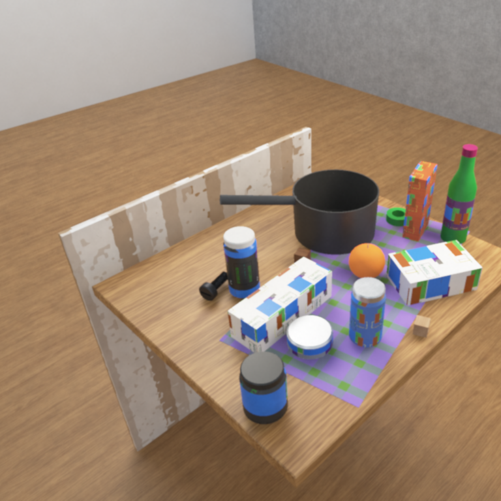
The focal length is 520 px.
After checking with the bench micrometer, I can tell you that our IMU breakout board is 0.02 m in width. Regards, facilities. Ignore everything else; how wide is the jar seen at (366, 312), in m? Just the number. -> 0.06
